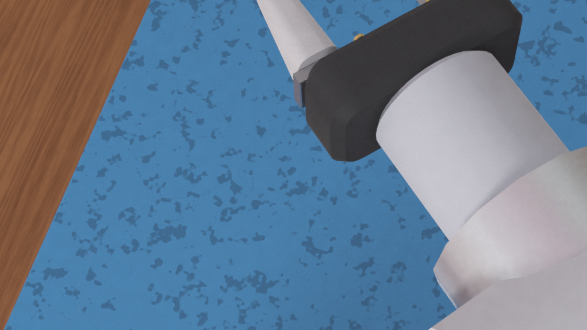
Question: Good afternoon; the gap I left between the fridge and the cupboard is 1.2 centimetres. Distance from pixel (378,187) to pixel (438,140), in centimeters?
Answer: Approximately 37 centimetres

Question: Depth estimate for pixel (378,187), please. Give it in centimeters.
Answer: Approximately 89 centimetres

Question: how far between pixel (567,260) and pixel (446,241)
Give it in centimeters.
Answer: Approximately 39 centimetres

